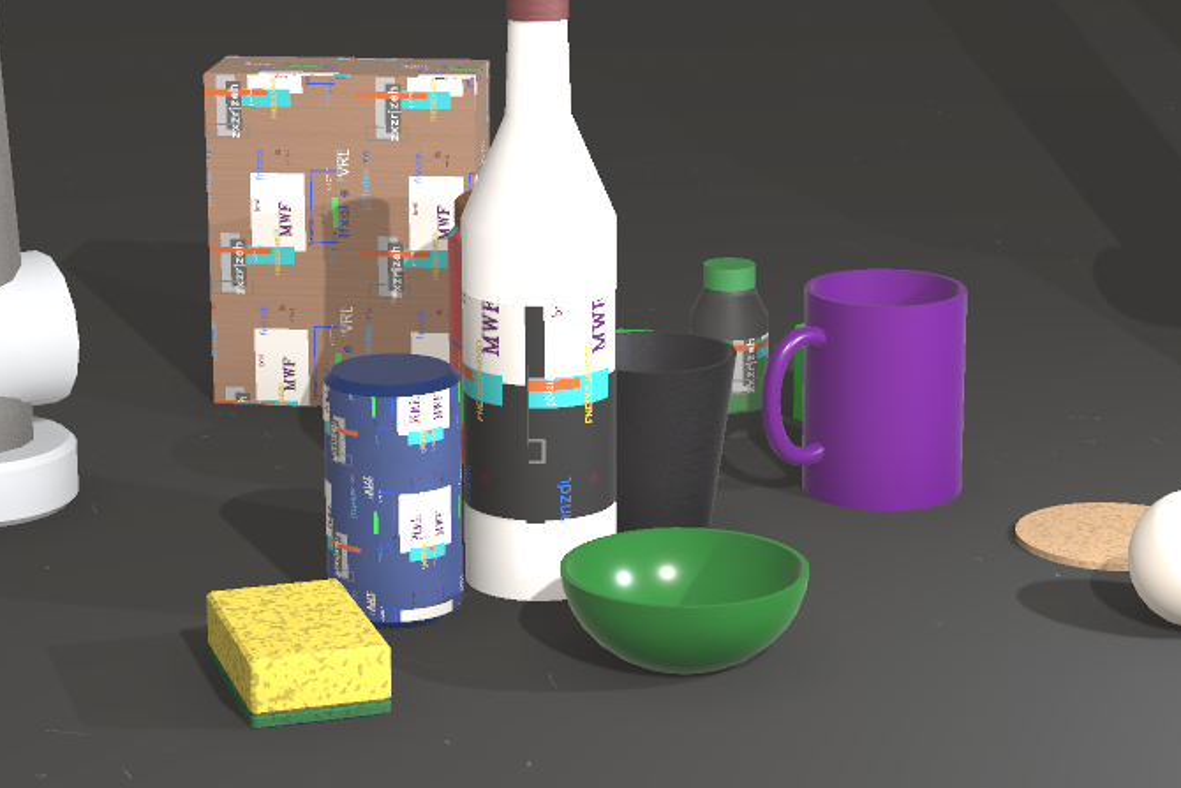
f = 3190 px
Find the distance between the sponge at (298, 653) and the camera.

1.41 metres

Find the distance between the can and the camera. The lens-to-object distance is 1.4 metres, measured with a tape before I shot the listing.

1.4 metres

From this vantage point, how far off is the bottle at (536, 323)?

1.42 metres

